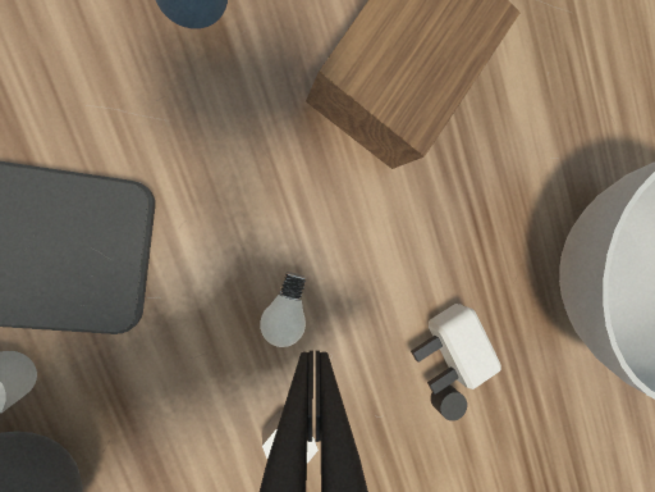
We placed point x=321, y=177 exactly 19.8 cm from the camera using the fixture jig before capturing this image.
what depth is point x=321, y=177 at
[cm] 19.8 centimeters
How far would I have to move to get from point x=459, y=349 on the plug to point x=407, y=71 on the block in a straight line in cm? Approximately 14.4 centimeters
